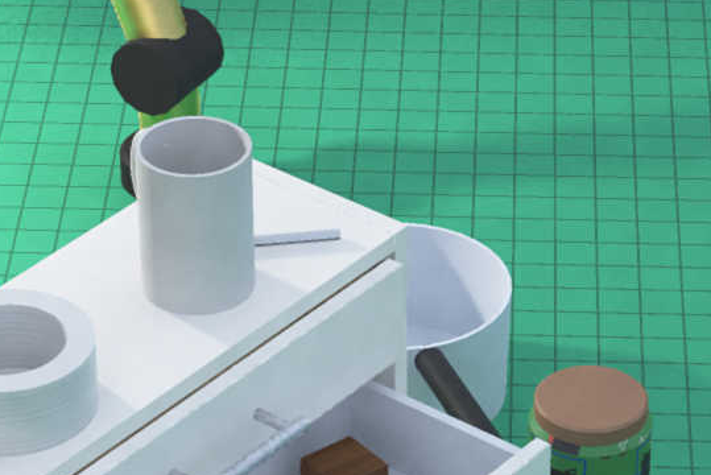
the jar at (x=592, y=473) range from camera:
2.39 m
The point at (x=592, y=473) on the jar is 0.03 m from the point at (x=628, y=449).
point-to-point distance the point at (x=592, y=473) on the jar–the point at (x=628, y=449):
0.03 m
